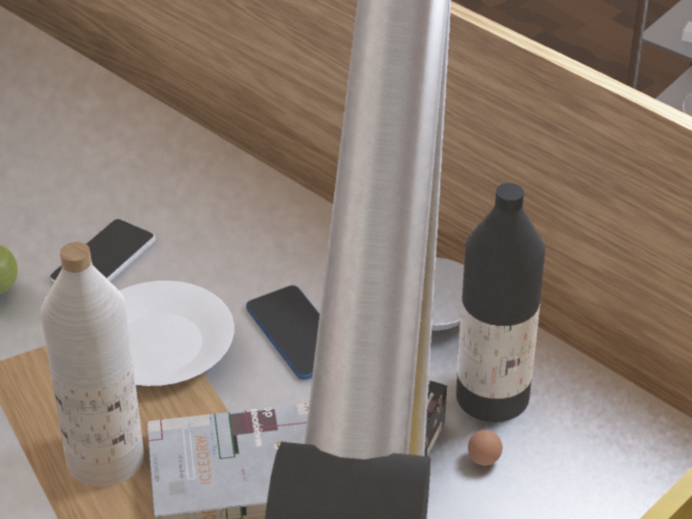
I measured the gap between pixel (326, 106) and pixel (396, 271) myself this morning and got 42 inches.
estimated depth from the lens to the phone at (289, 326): 72.3 inches
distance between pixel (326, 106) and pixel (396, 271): 42 inches
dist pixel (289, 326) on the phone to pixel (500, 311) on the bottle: 12.2 inches
